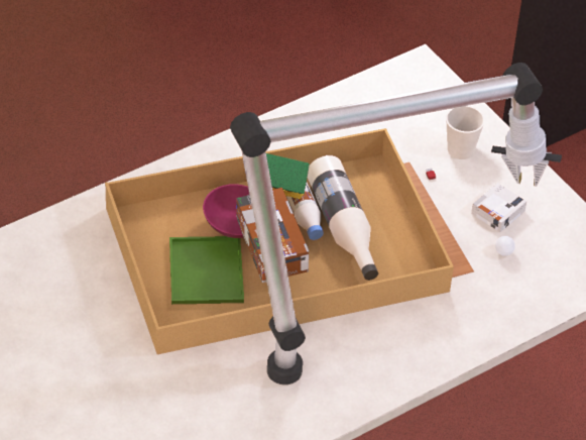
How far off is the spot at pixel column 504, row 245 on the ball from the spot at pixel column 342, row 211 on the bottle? About 0.33 m
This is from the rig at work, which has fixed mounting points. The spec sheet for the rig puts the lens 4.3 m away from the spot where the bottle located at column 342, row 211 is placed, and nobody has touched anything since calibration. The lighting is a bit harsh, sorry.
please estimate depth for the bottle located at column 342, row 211 4.3 m
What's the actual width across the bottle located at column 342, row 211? About 0.08 m
